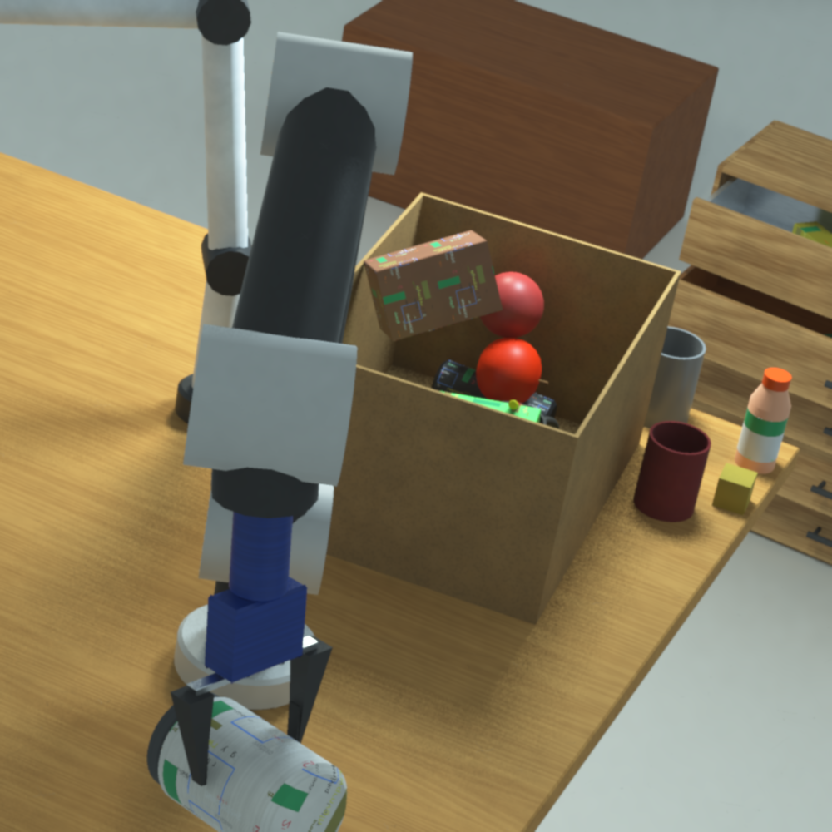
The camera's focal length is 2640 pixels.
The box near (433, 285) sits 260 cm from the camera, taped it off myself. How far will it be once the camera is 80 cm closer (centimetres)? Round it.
Going by the figure you gave, it's 180 cm.

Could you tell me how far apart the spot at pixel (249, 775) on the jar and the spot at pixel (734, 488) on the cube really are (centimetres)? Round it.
I get 100 cm.

